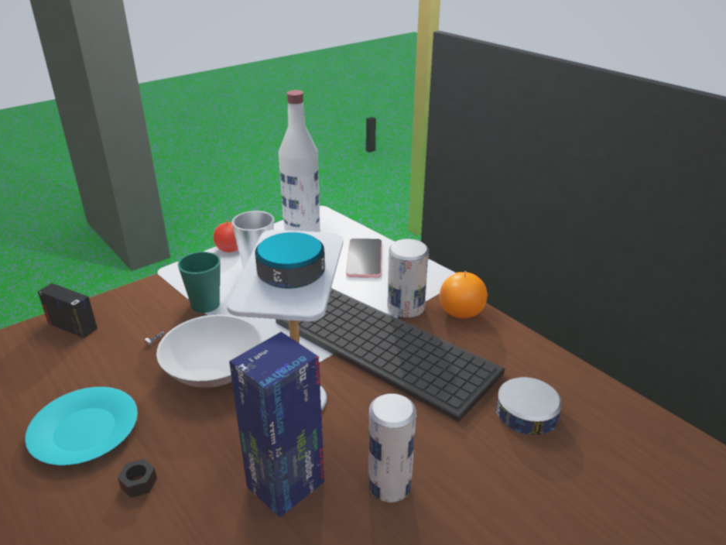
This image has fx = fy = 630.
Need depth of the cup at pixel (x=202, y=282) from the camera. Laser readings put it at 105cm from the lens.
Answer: 105cm
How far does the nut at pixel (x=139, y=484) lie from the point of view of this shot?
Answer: Approximately 76cm
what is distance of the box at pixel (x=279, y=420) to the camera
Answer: Approximately 67cm
